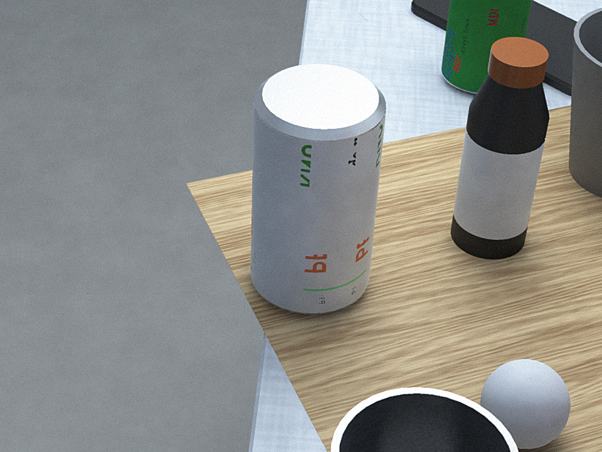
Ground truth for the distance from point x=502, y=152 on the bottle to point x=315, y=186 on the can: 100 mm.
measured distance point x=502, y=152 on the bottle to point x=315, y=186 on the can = 100 mm
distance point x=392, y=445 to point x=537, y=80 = 194 mm
